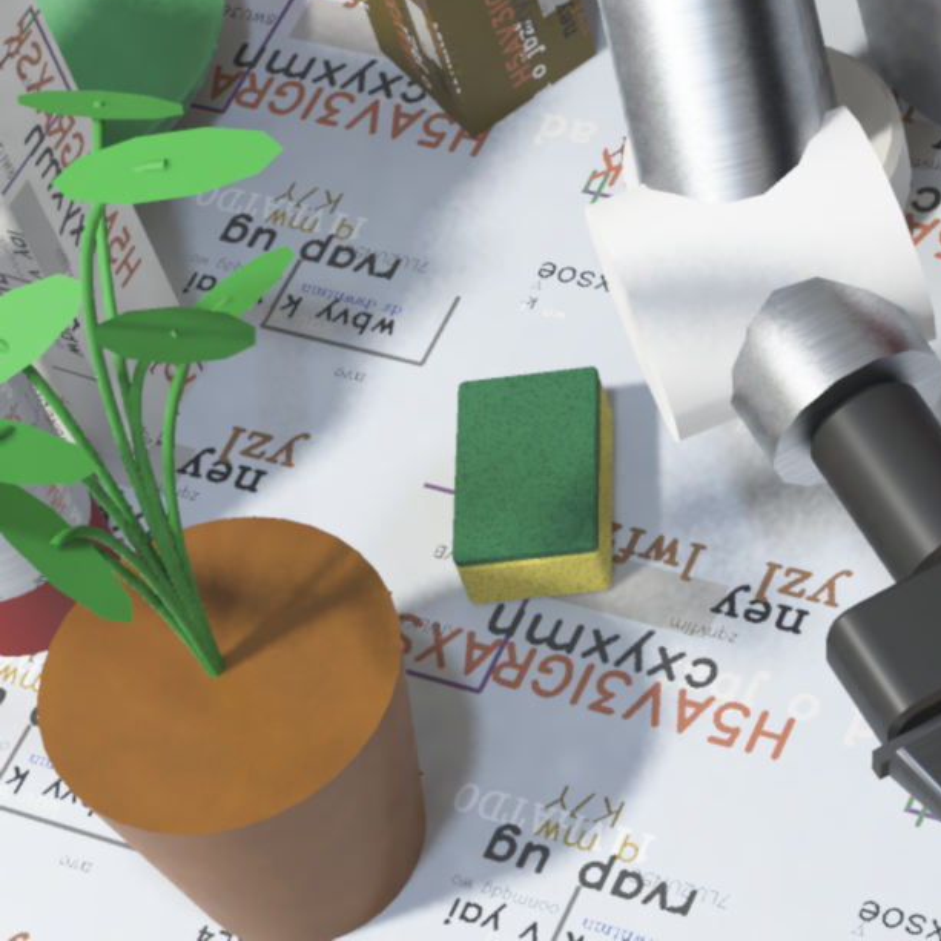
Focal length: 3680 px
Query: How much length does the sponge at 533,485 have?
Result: The longest visible dimension of the sponge at 533,485 is 9 cm.
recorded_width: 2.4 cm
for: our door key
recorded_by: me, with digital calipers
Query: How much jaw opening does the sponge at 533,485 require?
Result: Measured across, the sponge at 533,485 comes to 6 cm.
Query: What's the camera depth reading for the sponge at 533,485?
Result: The distance from the camera to the sponge at 533,485 is 146 cm.
